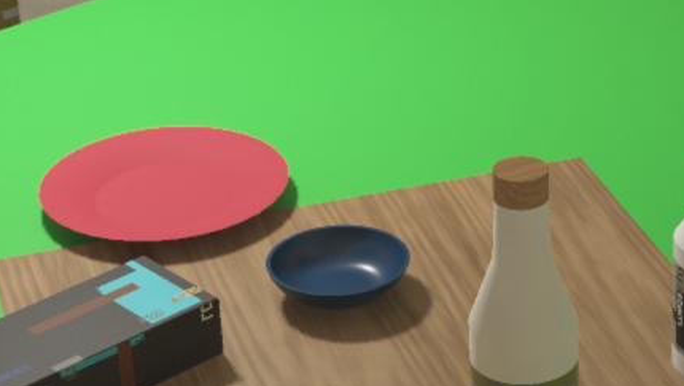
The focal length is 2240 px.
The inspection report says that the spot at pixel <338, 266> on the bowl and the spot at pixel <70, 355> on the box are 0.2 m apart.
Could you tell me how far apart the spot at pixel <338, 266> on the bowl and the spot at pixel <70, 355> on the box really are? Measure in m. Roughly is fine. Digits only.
0.2
